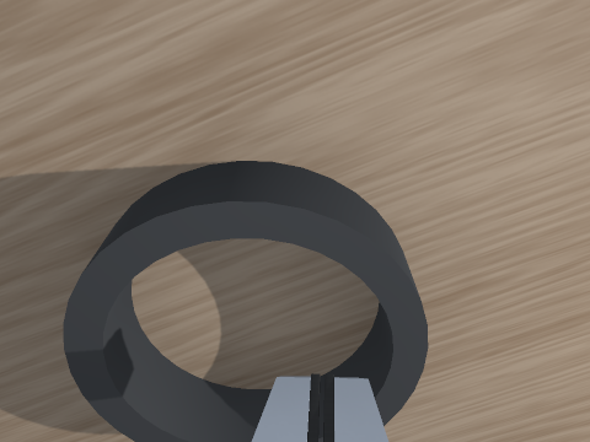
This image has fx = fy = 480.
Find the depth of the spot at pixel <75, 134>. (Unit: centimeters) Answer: 12
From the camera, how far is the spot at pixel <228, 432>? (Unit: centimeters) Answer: 15
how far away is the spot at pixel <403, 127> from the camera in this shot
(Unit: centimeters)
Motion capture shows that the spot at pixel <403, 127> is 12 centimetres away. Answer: 12
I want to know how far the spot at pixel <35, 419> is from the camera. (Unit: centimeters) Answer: 17
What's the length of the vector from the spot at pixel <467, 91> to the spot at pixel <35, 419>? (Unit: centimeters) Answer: 17
